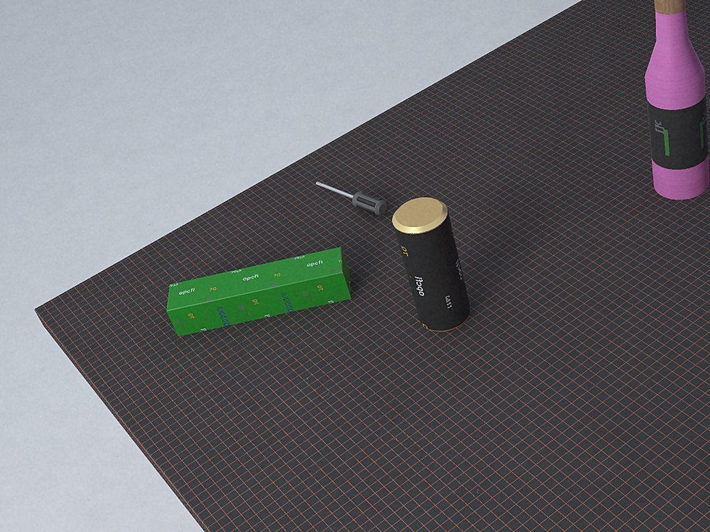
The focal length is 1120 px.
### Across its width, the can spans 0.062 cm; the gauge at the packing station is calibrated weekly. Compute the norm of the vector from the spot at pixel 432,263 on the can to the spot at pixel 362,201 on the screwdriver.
About 25.2 cm.

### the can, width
I think there's been a mix-up: it looks like 5.1 cm, not 0.062 cm.

